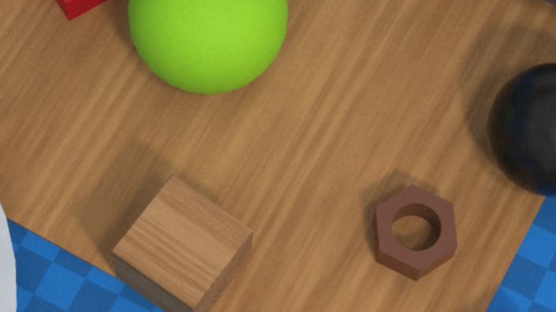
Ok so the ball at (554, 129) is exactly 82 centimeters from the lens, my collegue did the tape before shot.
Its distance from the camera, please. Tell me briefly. No need to estimate: it's 82 centimeters.
